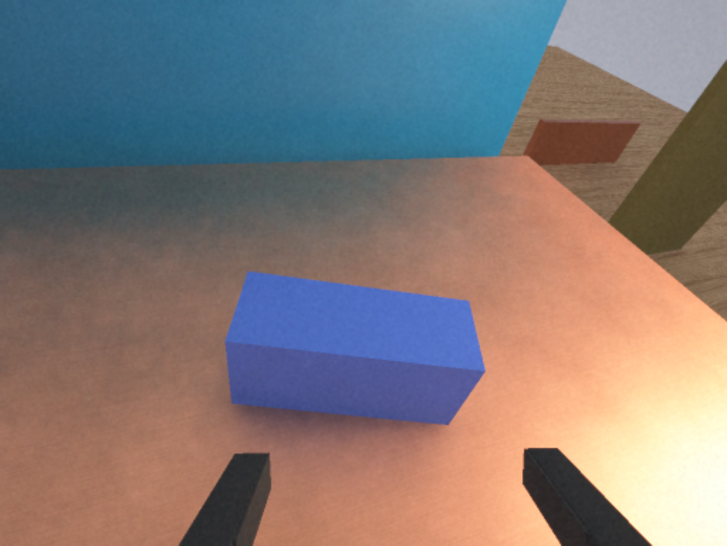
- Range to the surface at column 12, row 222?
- 12 in.
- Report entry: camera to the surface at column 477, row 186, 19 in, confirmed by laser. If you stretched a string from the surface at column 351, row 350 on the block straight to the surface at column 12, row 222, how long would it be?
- 12 in.
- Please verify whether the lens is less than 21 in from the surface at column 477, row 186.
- Yes.
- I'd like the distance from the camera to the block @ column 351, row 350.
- 8 in.
